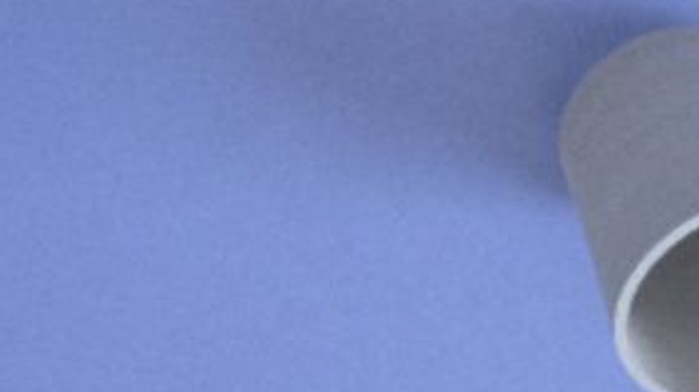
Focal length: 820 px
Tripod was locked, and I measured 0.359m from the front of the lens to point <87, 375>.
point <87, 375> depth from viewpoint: 0.359m
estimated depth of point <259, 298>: 0.33m
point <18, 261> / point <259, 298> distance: 0.093m
